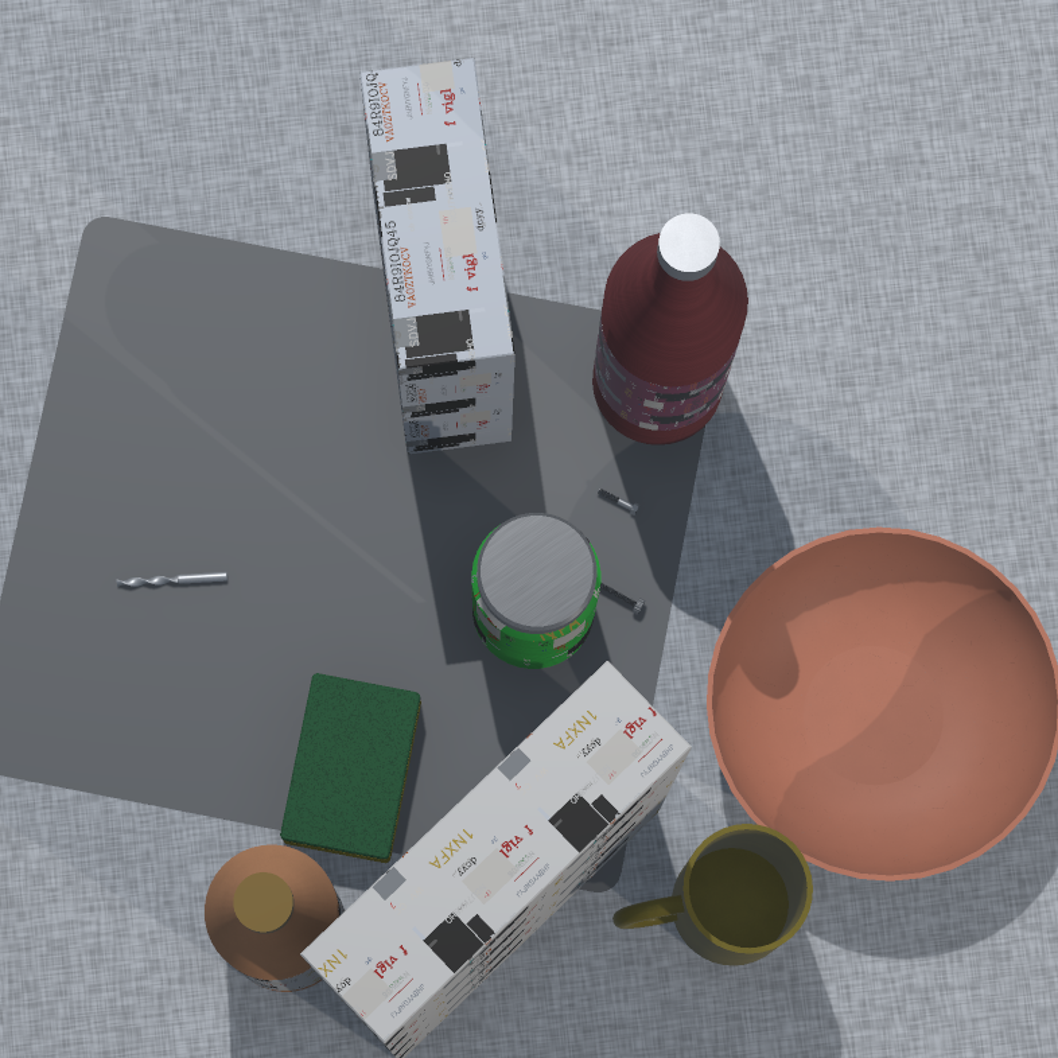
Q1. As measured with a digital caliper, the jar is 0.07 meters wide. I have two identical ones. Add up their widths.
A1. 0.14 meters

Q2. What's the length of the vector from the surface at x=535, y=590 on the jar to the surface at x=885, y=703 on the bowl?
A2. 0.25 meters

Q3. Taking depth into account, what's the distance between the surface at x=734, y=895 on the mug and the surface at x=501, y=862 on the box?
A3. 0.35 meters

